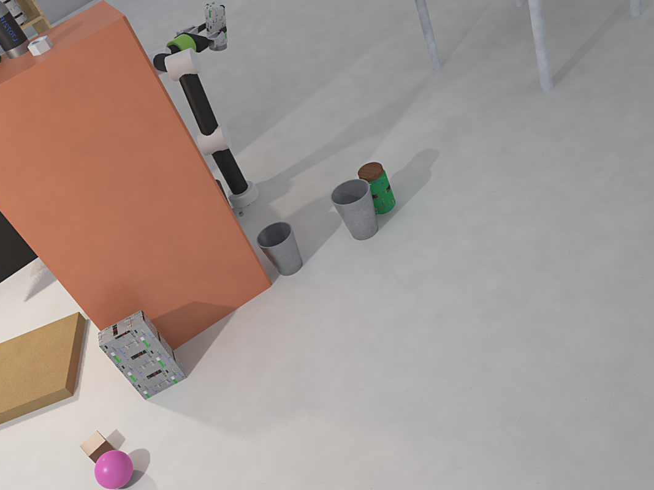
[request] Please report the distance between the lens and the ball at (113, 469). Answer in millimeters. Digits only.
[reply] 1121
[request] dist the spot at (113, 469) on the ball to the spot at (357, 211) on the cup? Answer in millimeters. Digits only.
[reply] 688
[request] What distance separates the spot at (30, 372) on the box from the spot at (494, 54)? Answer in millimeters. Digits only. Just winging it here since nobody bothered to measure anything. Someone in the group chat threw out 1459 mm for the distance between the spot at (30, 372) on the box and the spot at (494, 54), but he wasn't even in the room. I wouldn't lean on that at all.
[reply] 1476
